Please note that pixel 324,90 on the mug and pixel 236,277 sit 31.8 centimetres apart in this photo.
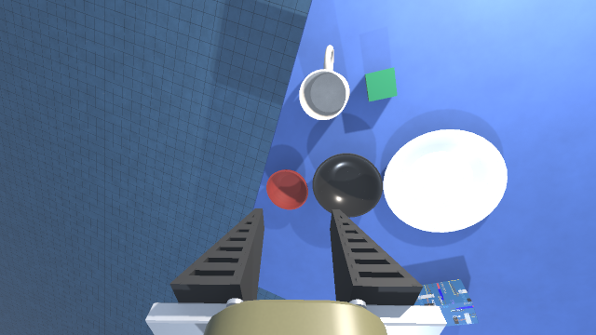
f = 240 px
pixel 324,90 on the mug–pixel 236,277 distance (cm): 31.8
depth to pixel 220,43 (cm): 81.2
